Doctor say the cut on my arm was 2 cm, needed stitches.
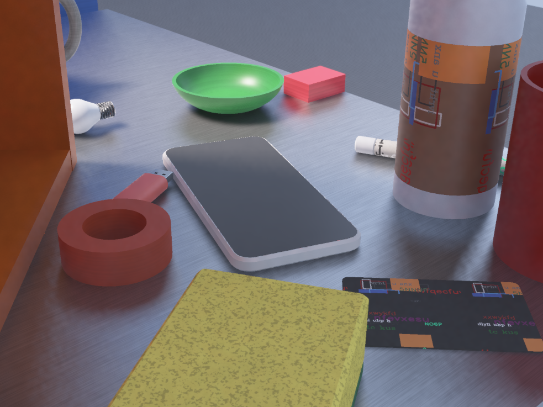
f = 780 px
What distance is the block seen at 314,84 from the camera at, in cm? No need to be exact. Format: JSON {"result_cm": 60}
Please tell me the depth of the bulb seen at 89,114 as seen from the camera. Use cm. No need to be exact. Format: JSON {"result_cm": 53}
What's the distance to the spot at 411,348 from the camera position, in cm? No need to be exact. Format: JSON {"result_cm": 33}
